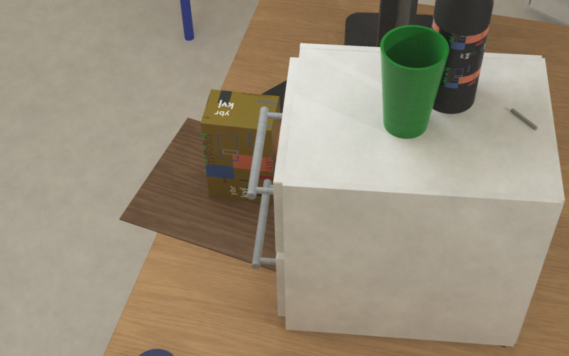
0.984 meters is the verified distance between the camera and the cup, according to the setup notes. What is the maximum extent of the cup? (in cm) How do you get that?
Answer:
Depth = 98.4 cm (your figure)
Edge pixels: (414, 25), (414, 137)
Size in pixels = 137 - 25 = 112 px
Focal length: about 910 px
True size = depth * size in pixels / focal length = 98.4 * 112 / 910 = 12.1 cm
